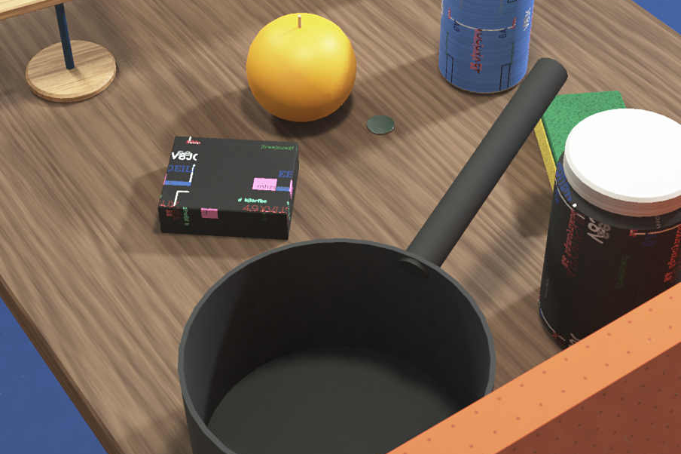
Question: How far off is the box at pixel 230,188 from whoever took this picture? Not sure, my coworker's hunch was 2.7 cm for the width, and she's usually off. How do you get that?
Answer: Actual size ≈ 8.9 cm
Opposite edges: (163, 183), (294, 191)
Size in pixels = sqrt((294 - 163)^2 + (191 - 183)^2) = 131 px
Focal length ≈ 1420 px
Depth = focal length * actual size / size in pixels = 1420 * 8.9 / 131 = 96.5 cm
